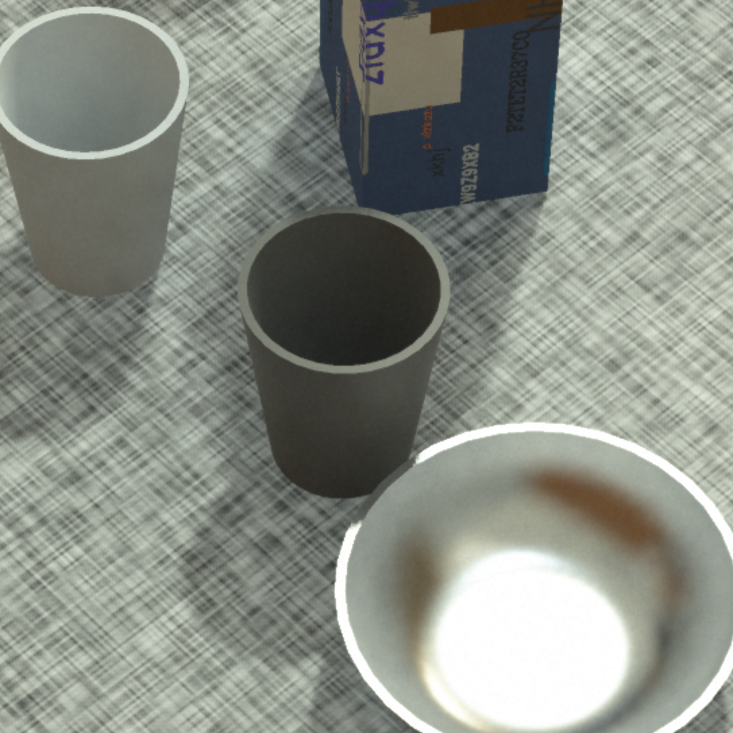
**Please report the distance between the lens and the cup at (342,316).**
1.34 metres.

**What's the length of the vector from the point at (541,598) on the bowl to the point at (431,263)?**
0.12 metres.

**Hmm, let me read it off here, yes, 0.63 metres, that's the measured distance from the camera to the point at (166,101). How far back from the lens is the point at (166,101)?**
0.63 metres.

